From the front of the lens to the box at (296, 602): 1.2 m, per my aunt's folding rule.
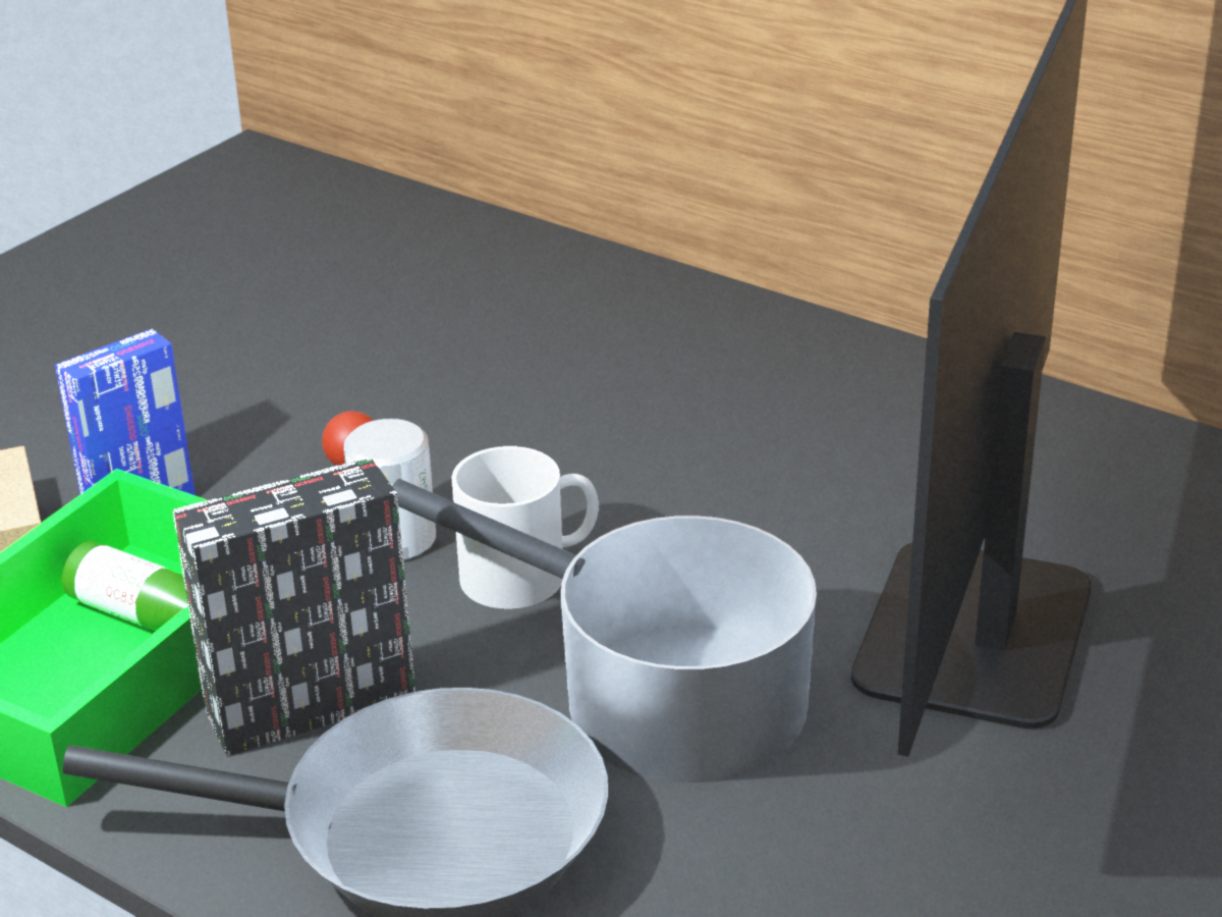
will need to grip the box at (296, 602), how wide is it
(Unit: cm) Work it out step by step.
Distance = 120.0 cm (from the question)
Edges: (193, 635), (404, 578)
Span in the image = sqrt((404 - 193)^2 + (635 - 578)^2) = 219 px
Focal length ≈ 2100 px
Real span = distance * span in the image / focal length = 120.0 * 219 / 2100 = 12.5 cm
